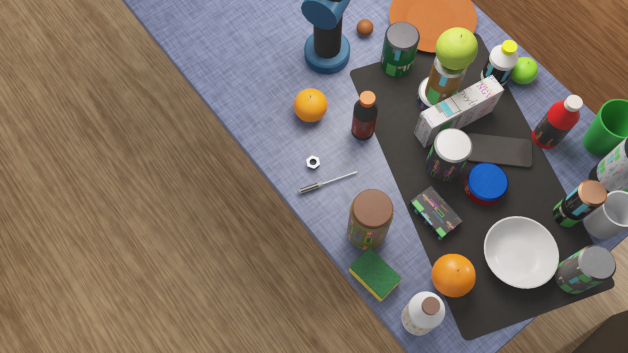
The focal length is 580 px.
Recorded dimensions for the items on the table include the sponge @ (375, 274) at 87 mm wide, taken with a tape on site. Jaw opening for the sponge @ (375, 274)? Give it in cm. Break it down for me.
True size ≈ 8.7 cm (your figure)
No estimate is needed, so the answer is 8.7 cm.
